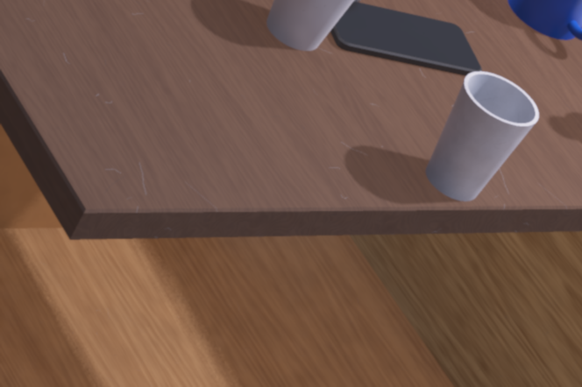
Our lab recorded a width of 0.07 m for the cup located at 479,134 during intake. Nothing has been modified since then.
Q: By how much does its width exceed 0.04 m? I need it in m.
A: 0.03 m
